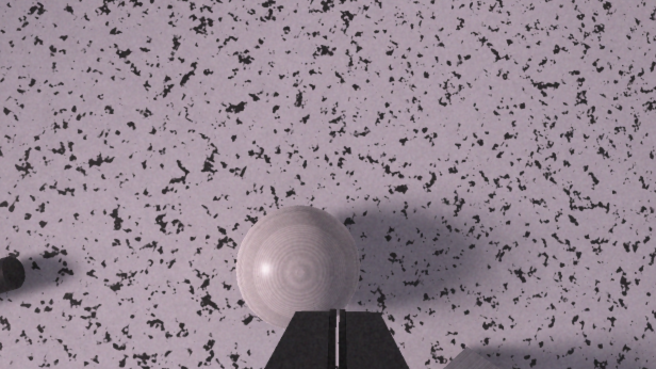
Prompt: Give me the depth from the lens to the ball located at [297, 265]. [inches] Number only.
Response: 6.8

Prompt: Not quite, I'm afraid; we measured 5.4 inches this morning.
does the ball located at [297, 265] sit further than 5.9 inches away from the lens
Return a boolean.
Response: false

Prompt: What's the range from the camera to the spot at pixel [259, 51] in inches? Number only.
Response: 7.4

